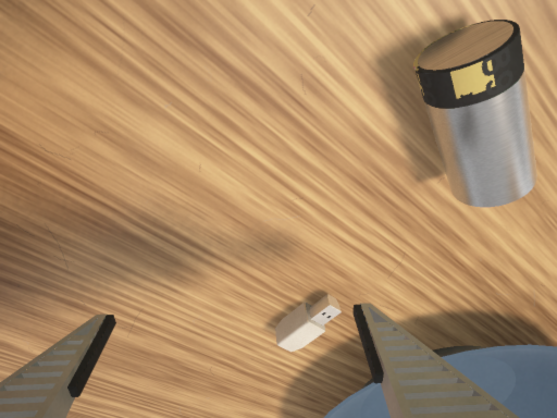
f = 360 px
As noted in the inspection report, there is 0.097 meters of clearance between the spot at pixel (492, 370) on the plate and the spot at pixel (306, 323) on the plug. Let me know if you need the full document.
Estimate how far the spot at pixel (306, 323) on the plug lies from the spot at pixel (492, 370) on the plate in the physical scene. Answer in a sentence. A string stretched from the spot at pixel (492, 370) on the plate to the spot at pixel (306, 323) on the plug would measure 0.097 meters.
